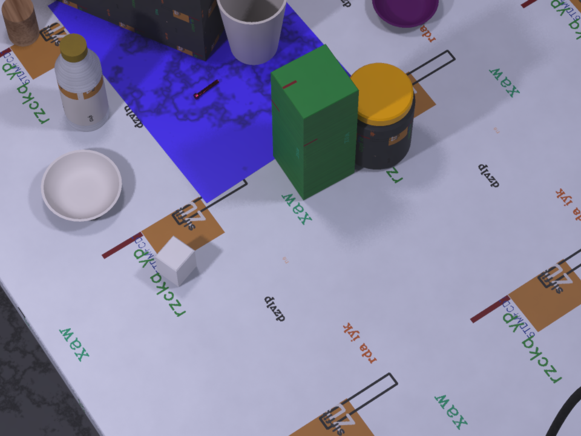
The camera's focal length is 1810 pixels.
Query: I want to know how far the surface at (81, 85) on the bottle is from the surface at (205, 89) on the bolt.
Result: My estimate is 0.17 m.
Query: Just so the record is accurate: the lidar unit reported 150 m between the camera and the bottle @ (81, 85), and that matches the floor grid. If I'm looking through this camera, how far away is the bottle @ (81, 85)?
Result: That 150 m doesn't fit this picture. I'd estimate 2.02 m.
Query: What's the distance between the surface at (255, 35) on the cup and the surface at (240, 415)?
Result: I get 0.44 m.
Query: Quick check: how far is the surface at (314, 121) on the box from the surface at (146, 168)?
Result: They're about 0.26 m apart.
